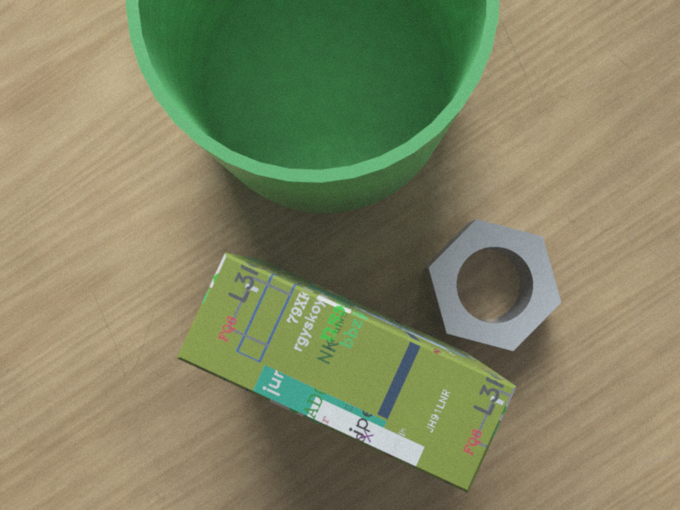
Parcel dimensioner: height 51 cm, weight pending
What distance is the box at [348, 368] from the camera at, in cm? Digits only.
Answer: 19.3
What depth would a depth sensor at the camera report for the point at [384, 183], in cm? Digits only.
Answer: 22.6
